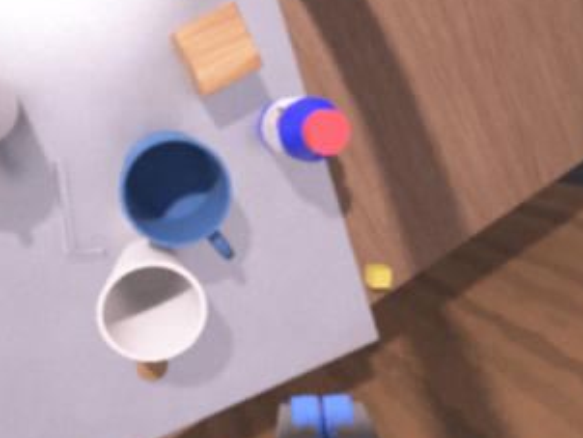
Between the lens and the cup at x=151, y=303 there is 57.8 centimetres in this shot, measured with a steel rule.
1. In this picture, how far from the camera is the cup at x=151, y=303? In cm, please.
57.8
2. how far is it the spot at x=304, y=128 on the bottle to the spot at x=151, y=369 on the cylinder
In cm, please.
34.6
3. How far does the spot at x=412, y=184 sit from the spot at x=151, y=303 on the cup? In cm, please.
36.8
